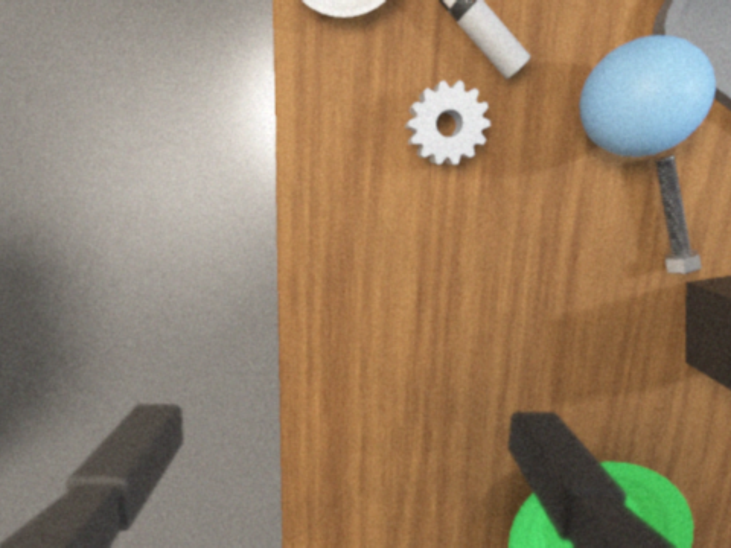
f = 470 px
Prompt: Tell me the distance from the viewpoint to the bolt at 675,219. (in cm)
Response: 32.3 cm

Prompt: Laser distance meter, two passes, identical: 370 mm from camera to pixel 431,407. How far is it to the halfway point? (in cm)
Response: 18.5 cm

